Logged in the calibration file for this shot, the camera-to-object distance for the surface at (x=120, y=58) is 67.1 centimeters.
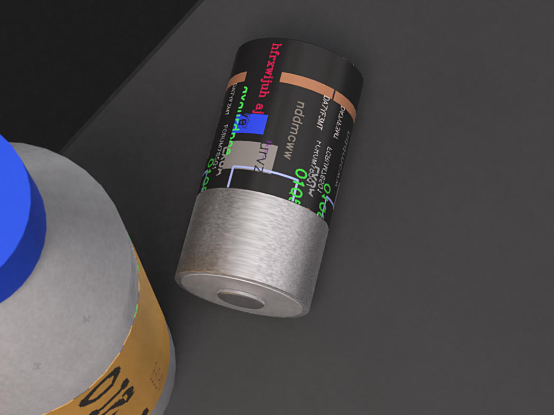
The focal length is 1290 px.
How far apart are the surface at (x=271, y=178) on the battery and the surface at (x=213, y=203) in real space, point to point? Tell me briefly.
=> Straight line: 1.1 centimeters.
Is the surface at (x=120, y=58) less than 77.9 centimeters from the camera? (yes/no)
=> yes
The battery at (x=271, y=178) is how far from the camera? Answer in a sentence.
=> That's 22.8 centimeters.
